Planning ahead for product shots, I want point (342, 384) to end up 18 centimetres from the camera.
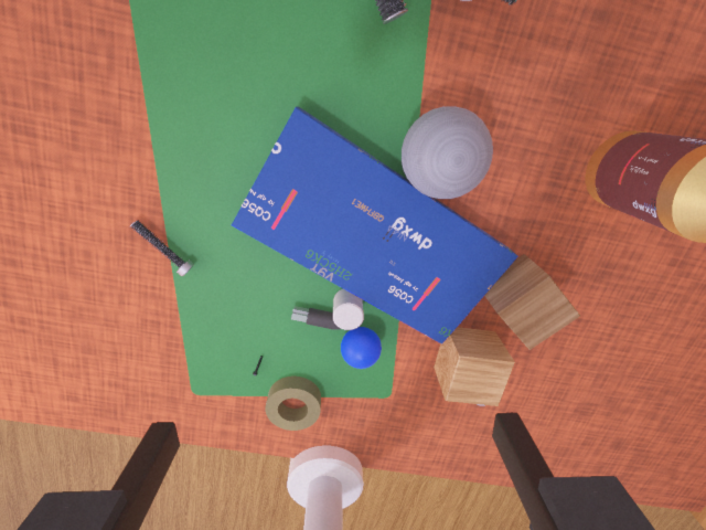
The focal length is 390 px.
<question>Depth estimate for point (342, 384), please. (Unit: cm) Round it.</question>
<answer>Around 42 centimetres</answer>
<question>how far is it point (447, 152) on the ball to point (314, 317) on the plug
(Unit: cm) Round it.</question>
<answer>Around 19 centimetres</answer>
